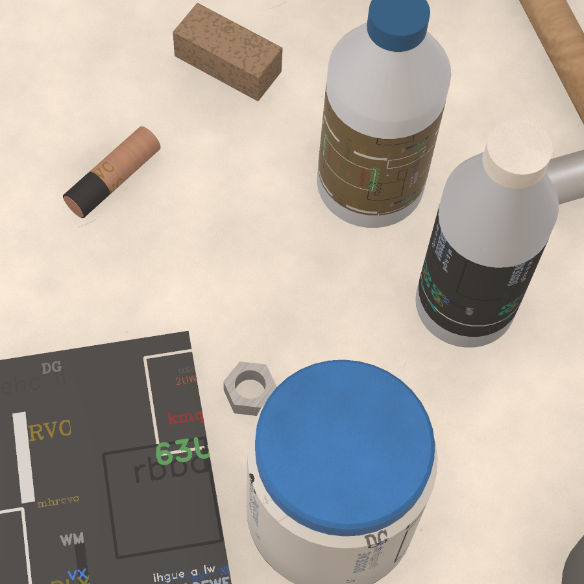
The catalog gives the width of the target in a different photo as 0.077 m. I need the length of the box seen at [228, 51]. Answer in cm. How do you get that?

Distance ≈ 82.5 cm
Endpoints: (179, 24), (275, 77)
Apparent size = √((275 − 179)² + (77 − 24)²) = 110 px
Focal length ≈ 1340 px
Real size = distance × apparent size / focal length = 82.5 × 110 / 1340 = 6.8 cm
